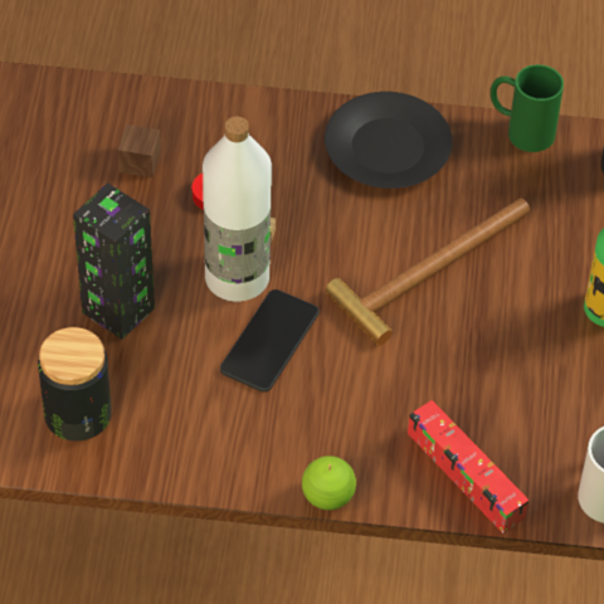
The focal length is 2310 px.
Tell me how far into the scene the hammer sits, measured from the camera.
3.13 metres
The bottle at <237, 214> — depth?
2.98 metres
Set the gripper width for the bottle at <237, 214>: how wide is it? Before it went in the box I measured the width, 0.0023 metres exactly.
Roughly 0.08 metres. The 0.0023 metres figure must have the wrong number or unit.
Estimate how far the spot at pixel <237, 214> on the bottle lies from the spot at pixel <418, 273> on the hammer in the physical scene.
0.3 metres
